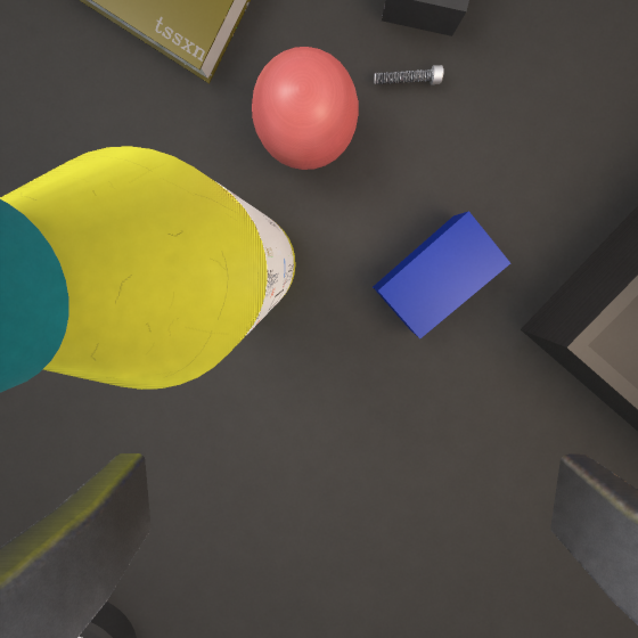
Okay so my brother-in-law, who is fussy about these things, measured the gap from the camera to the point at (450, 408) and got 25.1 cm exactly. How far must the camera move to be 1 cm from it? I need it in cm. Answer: 24.1 cm
